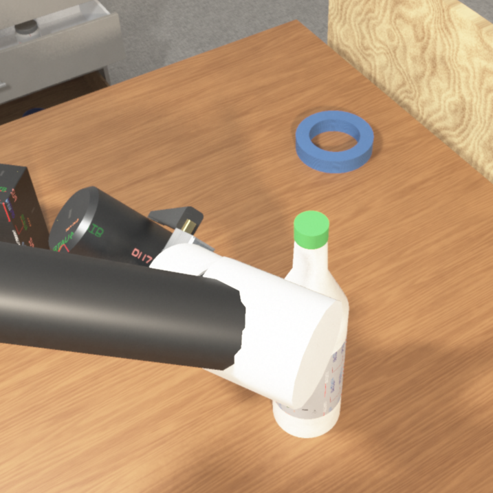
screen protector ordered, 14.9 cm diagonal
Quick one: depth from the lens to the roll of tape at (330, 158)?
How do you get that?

True size: about 11.3 cm
Edge pixels: (296, 141), (373, 141)
Apparent size = 373 - 296 = 77 px
Focal length: about 800 px
Depth = focal length * true size / apparent size = 800 * 11.3 / 77 = 117.4 cm
